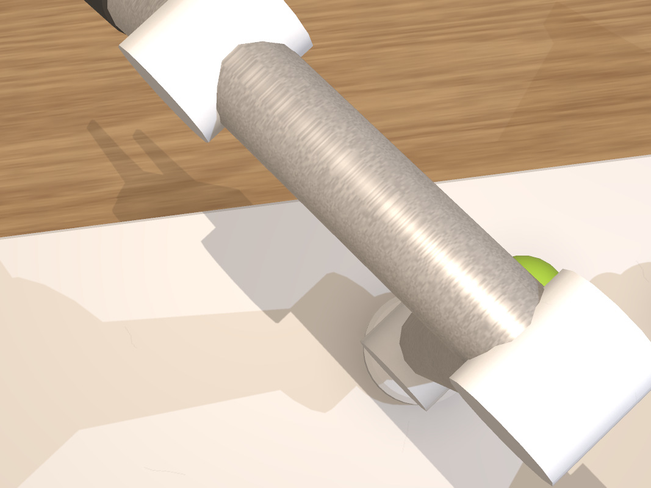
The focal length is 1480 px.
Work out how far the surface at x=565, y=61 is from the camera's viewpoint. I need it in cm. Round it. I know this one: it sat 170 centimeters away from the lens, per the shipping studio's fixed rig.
170 centimeters

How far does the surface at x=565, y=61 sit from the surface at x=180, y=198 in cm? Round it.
47 centimeters

